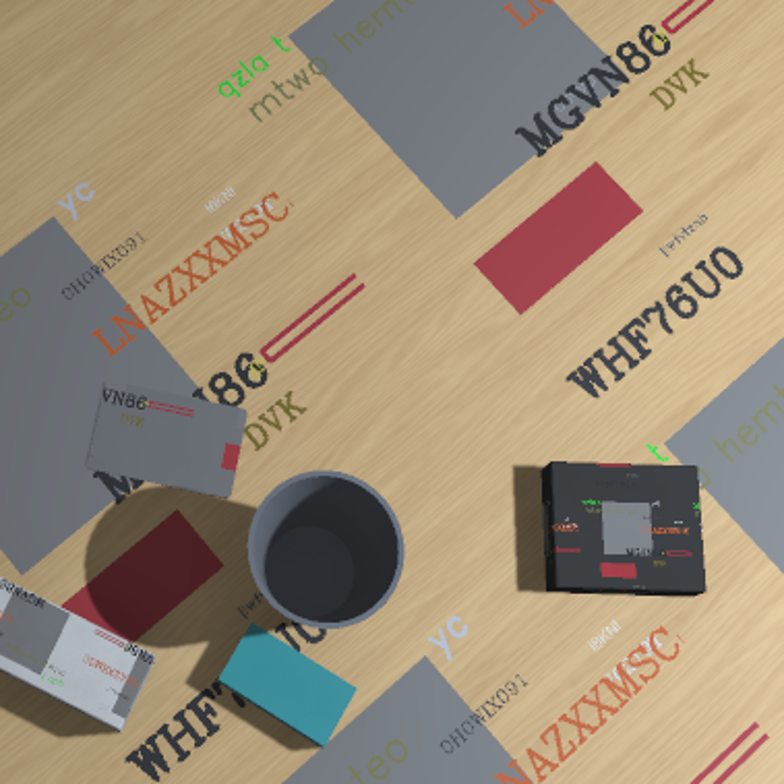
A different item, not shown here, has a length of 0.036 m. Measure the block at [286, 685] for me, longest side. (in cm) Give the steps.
Distance ≈ 97.5 cm
Edges: (235, 652), (340, 718)
Span in the image = sqrt((340 - 235)^2 + (718 - 652)^2) = 124 px
Focal length ≈ 1770 px
Actual span = distance * span in the image / focal length = 97.5 * 124 / 1770 = 6.8 cm
